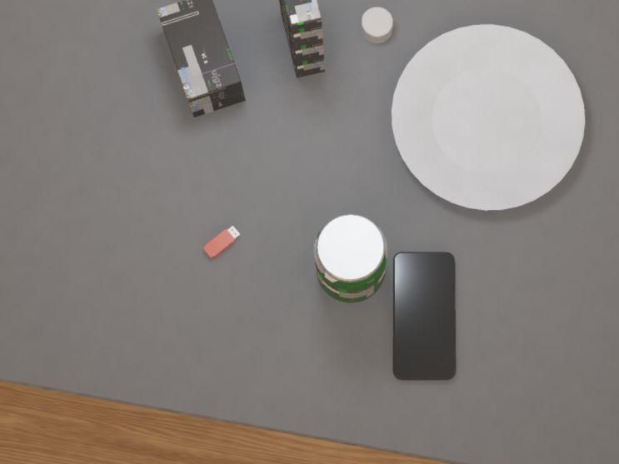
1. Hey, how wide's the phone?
roughly 8 cm
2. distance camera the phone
roughly 181 cm
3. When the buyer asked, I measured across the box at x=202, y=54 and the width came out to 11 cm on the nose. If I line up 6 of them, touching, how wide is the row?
66 cm
